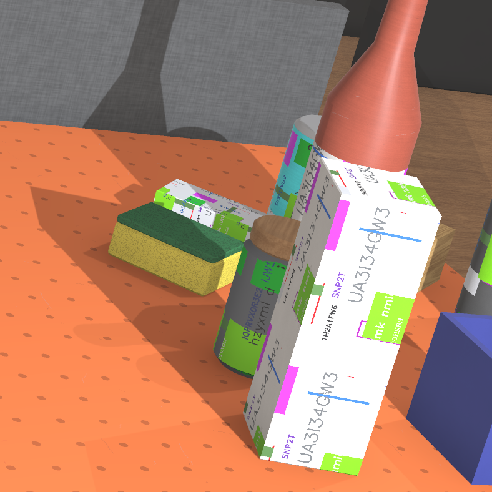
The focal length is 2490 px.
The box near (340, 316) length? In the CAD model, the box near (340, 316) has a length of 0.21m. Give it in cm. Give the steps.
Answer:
True size = 21.0 cm (as stated)
Answer: 21.0 cm
